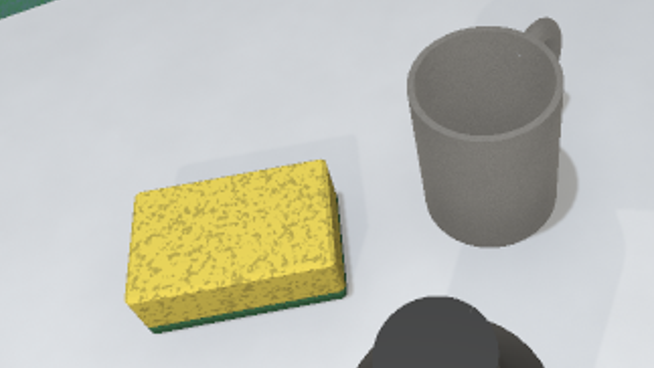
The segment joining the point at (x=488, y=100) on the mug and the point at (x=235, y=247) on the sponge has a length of 13.6cm.
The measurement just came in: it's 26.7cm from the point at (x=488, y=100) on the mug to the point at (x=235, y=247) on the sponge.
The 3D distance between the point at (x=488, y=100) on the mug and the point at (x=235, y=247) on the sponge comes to 26.7cm.
